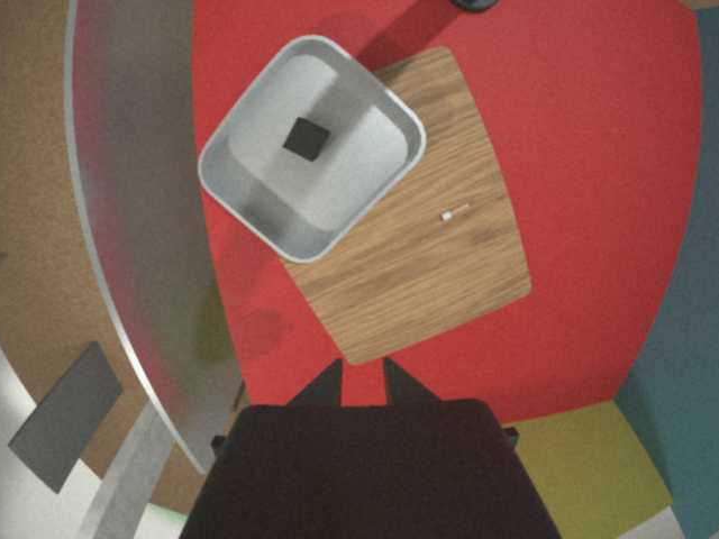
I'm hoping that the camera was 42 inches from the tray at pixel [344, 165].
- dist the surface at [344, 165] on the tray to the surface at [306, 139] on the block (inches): 3
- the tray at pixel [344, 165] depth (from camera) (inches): 16.7
